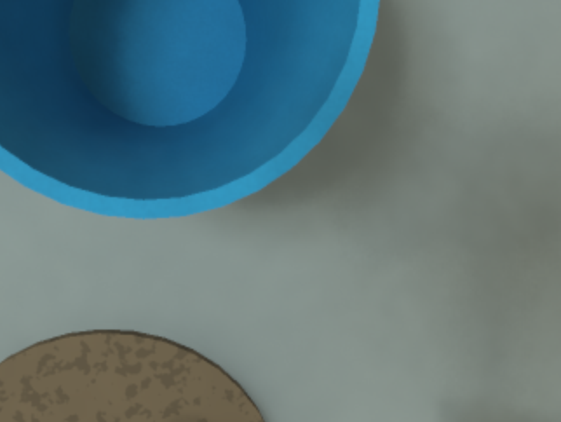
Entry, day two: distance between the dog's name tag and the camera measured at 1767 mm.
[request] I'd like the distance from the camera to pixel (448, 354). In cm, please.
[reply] Roughly 20.5 centimetres
